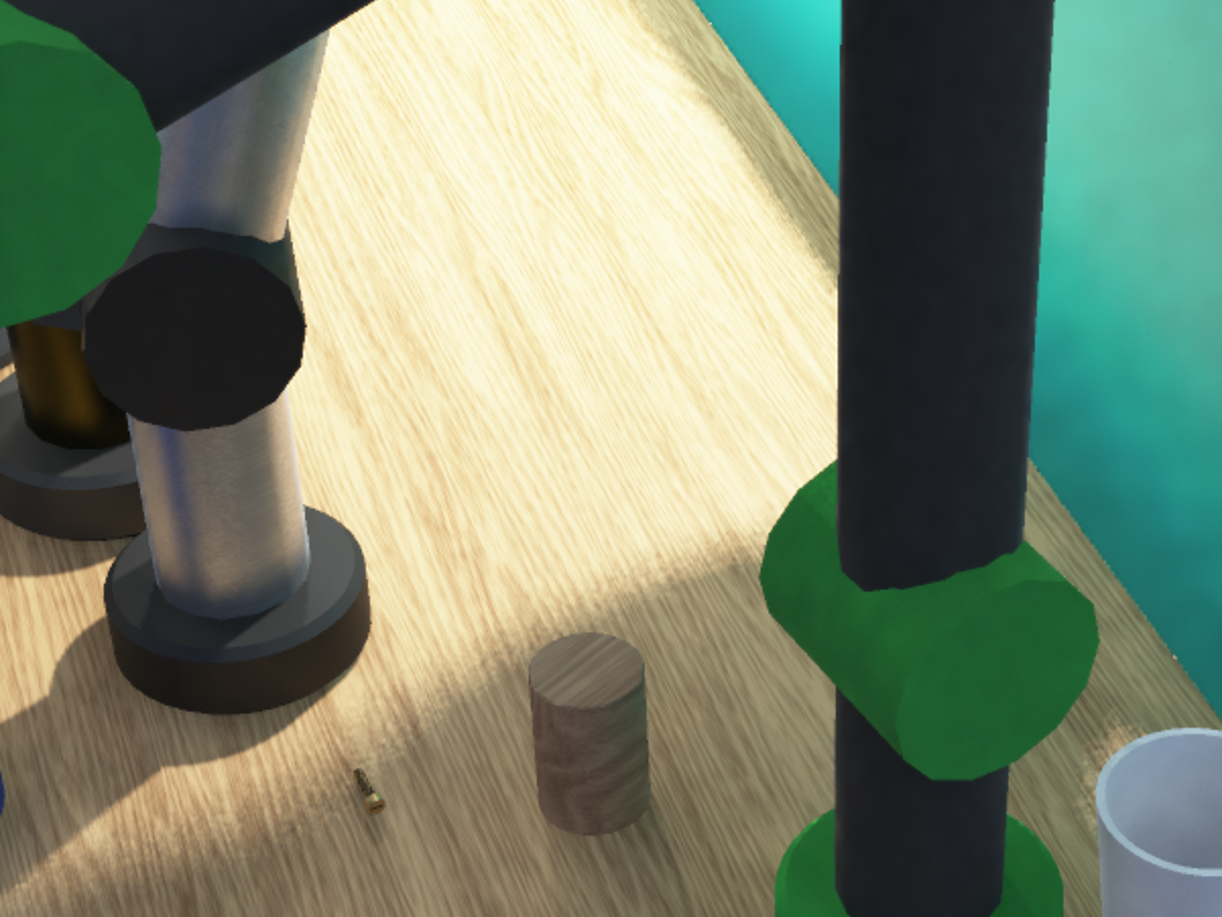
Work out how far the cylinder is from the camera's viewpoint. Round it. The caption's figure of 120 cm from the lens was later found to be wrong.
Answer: 106 cm.
